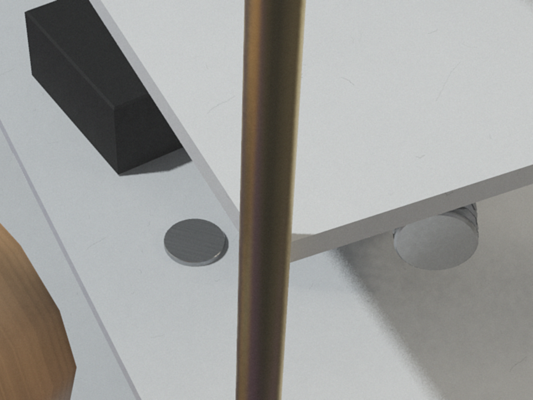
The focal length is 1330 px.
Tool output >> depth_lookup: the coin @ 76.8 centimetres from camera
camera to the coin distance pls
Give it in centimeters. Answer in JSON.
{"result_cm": 76.8}
